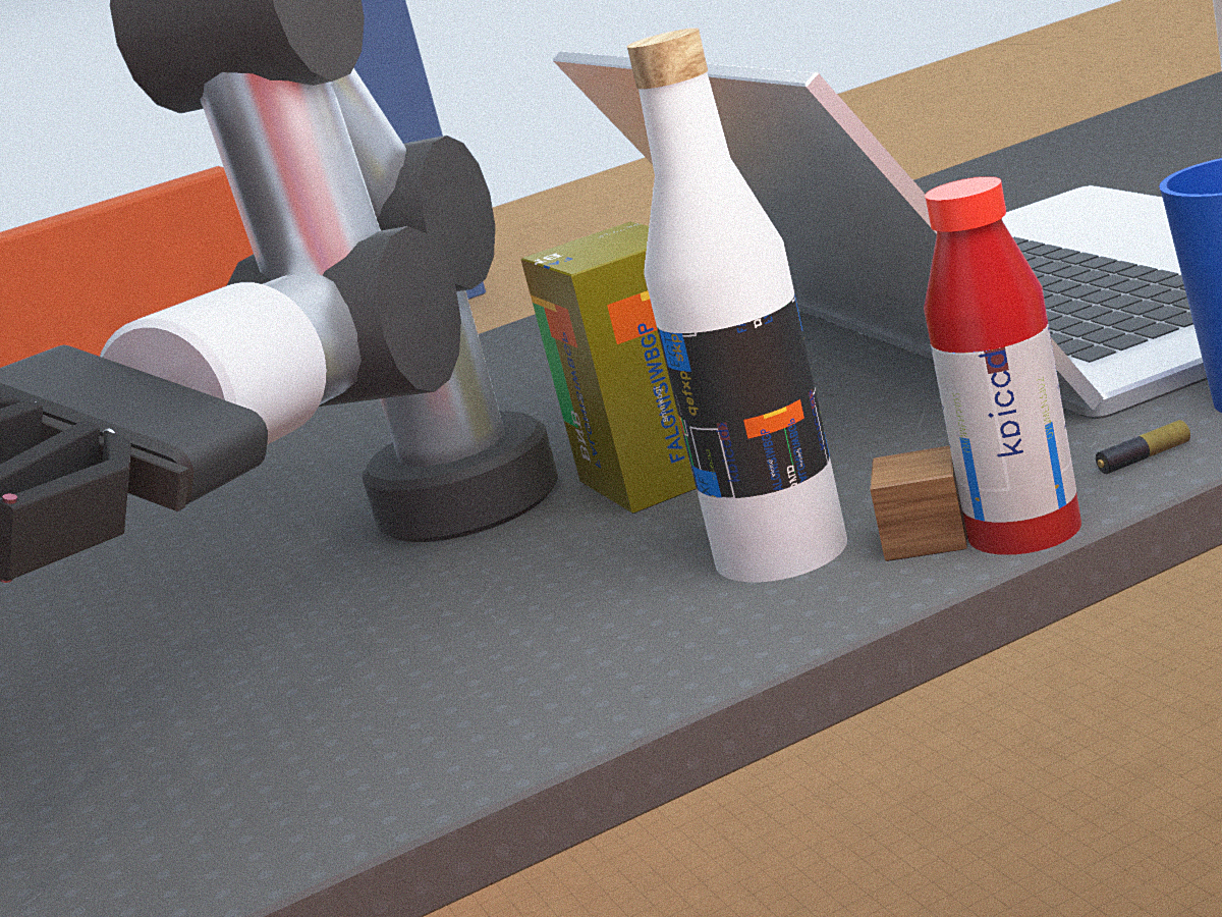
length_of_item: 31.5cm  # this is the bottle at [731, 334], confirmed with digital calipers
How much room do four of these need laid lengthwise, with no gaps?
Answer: 126cm.
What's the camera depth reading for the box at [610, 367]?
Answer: 115.4cm.
